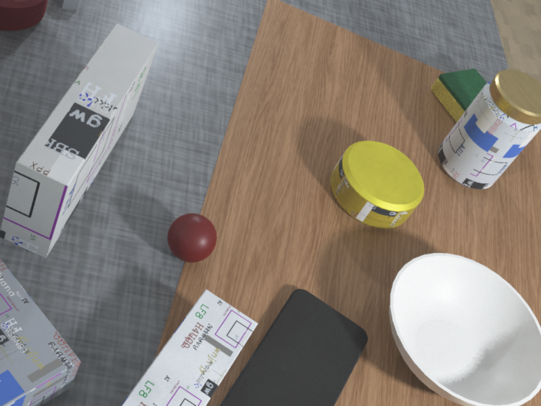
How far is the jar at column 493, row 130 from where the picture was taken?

It's about 84.3 centimetres away.

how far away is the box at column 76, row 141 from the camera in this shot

The box at column 76, row 141 sits about 63.1 centimetres away.

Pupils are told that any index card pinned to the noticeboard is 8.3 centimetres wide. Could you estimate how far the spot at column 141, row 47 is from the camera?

About 71.9 centimetres.

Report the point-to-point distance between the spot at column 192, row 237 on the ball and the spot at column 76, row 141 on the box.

About 12 centimetres apart.

